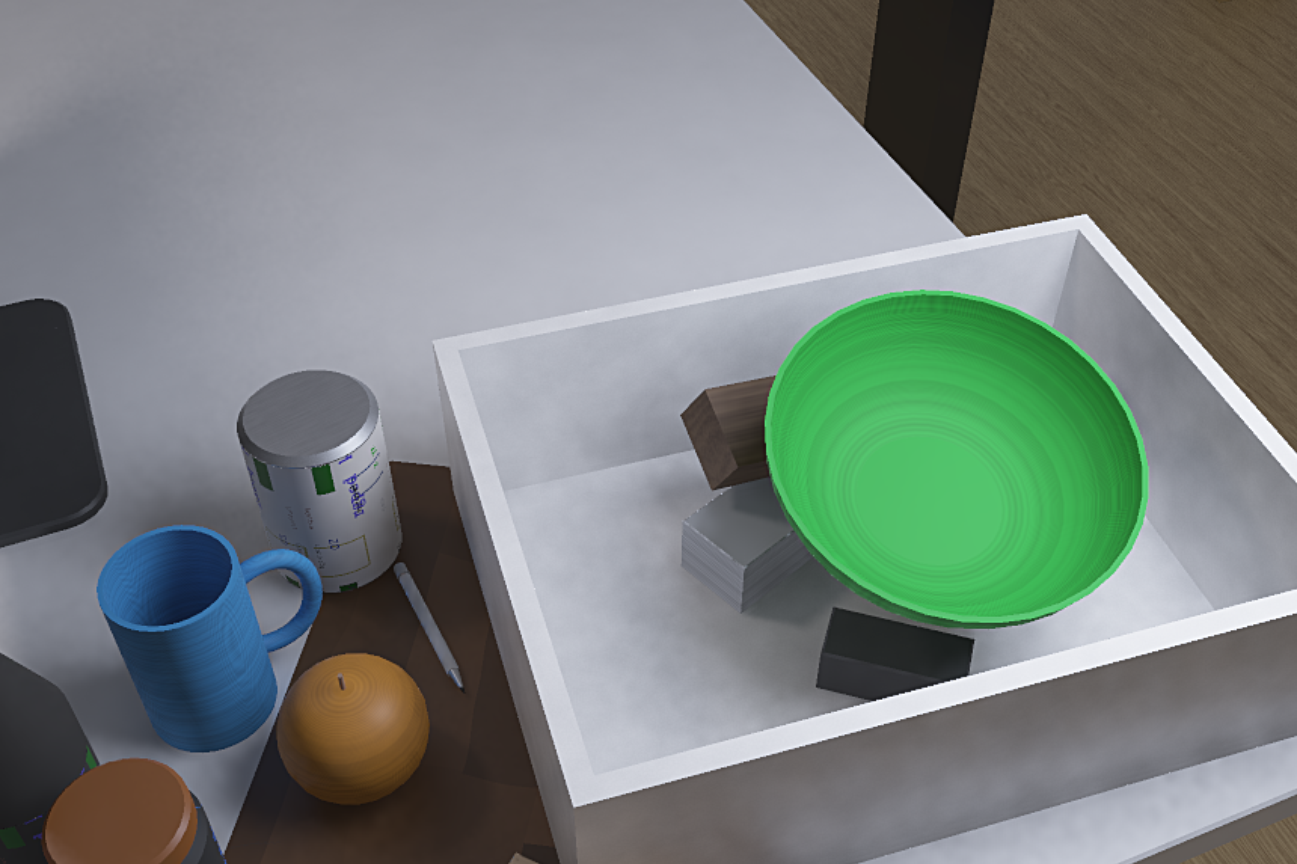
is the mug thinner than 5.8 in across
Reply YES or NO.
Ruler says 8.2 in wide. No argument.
NO

